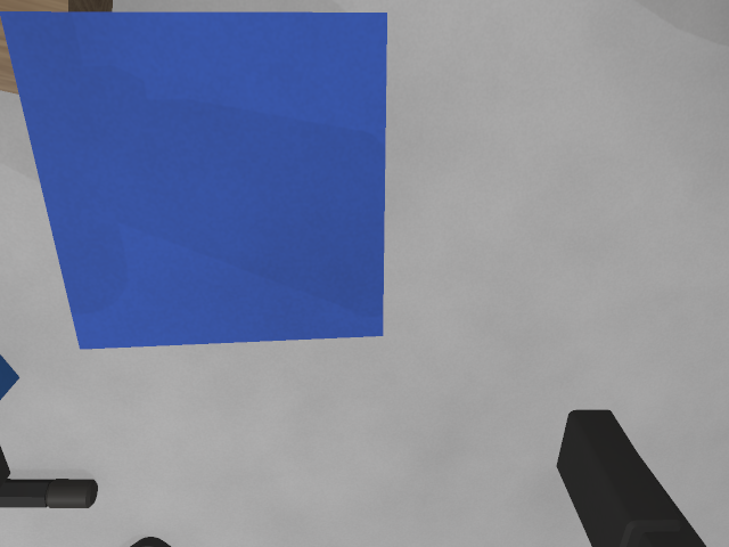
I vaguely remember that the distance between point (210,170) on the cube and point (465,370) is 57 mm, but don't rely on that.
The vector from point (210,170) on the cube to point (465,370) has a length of 113 mm.
